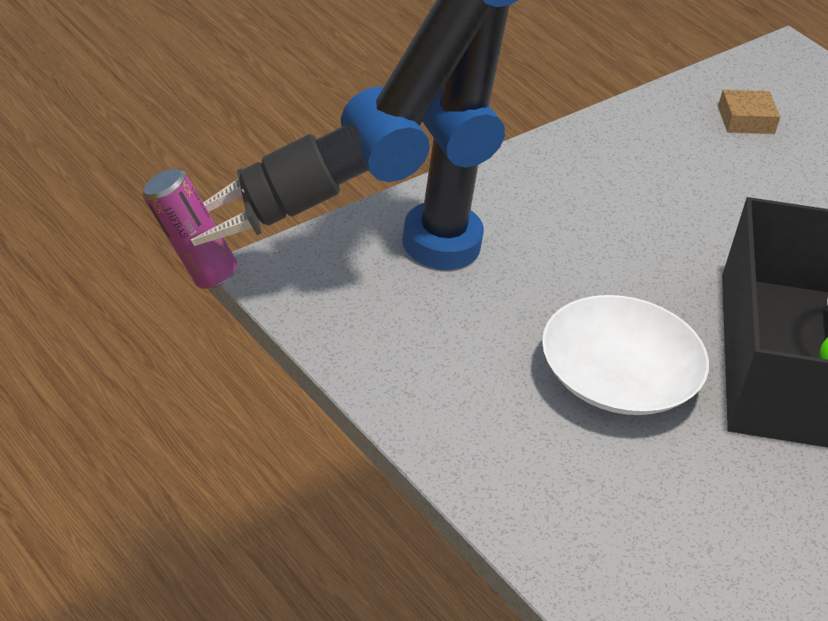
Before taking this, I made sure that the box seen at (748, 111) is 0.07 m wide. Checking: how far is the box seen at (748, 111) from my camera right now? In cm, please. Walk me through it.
Physical size = 7.0 cm, as given
Endpoints: (719, 110), (777, 112)
Size in the image = √((777 - 719)² + (112 - 110)²) = 58 px
Focal length ≈ 1690 px
Distance from the camera = focal length · physical size / size in the image = 1690 · 7.0 / 58 = 204.0 cm
